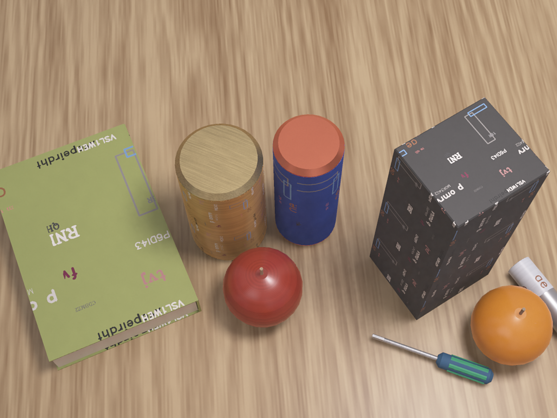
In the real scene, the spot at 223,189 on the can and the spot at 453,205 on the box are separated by 17 centimetres, point to point.
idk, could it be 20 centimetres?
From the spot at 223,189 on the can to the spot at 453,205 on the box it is 17 centimetres.
